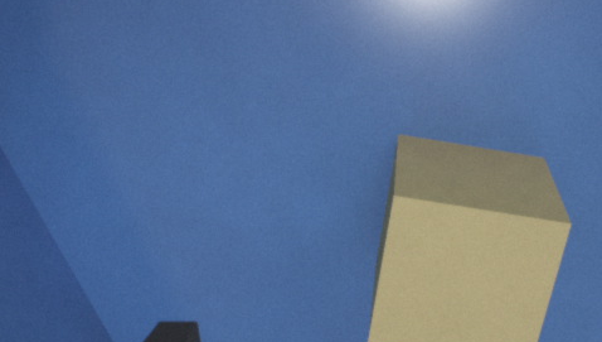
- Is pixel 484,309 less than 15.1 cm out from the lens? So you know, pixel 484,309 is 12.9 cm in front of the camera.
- Yep
